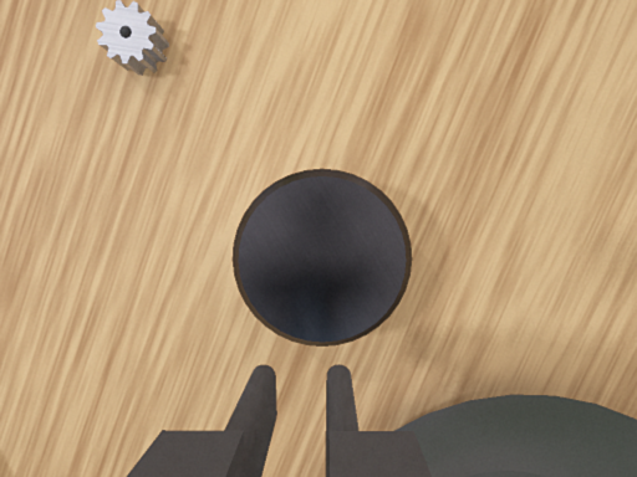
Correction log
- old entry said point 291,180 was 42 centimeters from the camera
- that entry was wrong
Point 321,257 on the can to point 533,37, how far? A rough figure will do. 16 centimeters
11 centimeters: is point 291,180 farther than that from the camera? yep
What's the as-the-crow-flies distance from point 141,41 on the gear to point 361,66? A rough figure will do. 11 centimeters
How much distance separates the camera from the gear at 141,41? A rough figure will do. 16 centimeters
